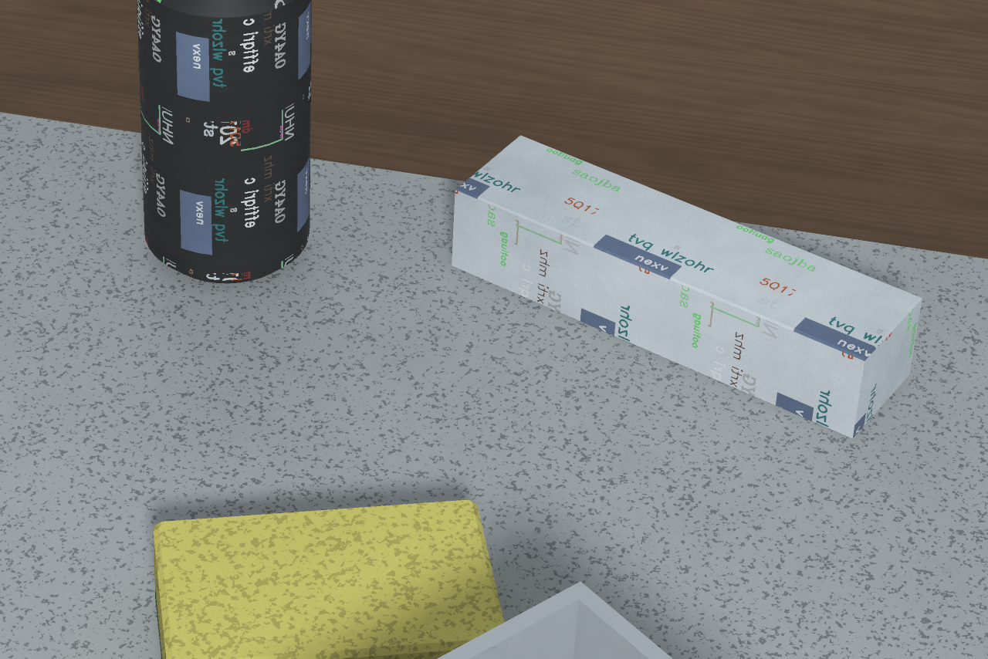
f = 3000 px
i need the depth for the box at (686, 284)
roughly 113.7 centimetres
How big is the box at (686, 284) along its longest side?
roughly 19 centimetres
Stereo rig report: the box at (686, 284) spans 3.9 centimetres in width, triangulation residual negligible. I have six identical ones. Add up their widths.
23.4 centimetres
